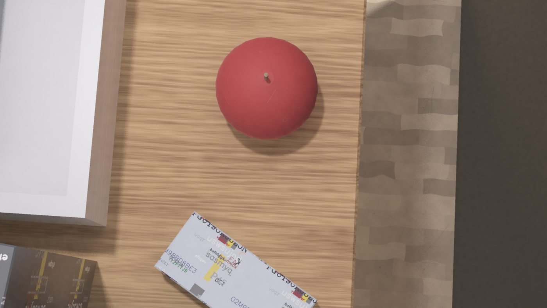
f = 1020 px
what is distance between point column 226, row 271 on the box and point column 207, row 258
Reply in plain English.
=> 0.014 meters
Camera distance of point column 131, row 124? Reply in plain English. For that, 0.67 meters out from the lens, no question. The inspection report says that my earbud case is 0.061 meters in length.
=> That's 0.67 meters.
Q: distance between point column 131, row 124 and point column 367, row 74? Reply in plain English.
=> I get 0.909 meters.
